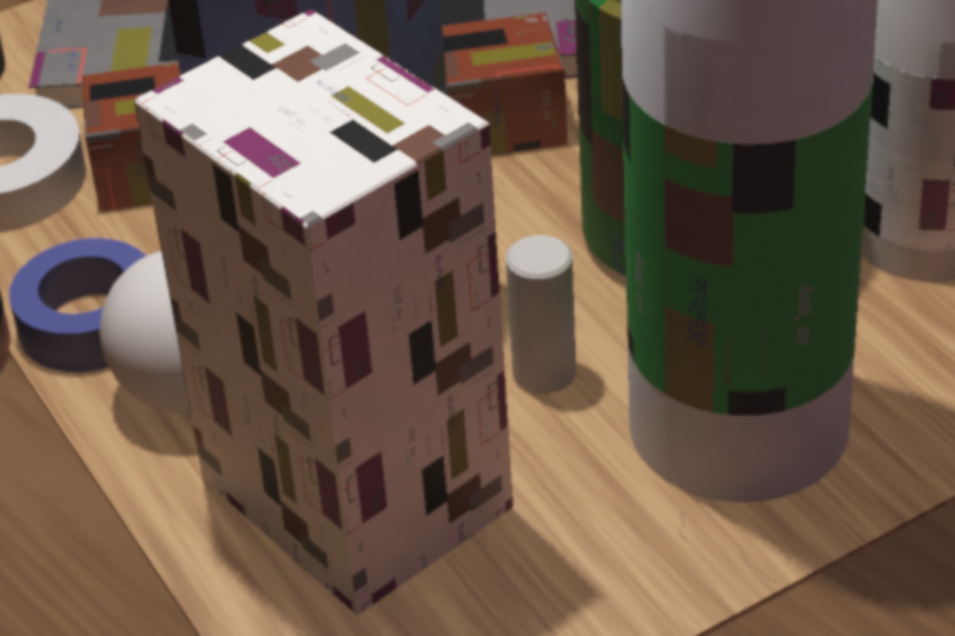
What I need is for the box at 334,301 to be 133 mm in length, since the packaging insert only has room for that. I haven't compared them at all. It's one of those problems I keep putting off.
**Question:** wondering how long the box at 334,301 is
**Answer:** 185 mm

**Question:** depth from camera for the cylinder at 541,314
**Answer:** 768 mm

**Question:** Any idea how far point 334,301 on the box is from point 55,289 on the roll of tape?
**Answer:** 230 mm

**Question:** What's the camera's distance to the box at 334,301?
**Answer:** 639 mm

